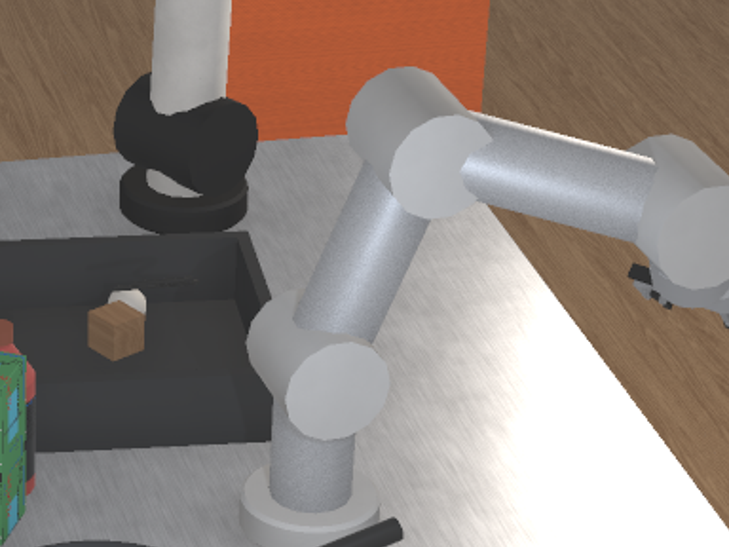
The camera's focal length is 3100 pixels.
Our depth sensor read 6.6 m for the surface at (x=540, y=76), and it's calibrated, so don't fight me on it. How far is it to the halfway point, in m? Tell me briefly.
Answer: It works out to 3.3 m.
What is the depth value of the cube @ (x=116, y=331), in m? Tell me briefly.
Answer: It's 3.41 m away.
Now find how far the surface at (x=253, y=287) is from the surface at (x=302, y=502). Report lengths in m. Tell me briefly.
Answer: I get 0.41 m.
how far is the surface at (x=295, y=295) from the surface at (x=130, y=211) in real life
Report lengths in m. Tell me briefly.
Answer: 0.69 m
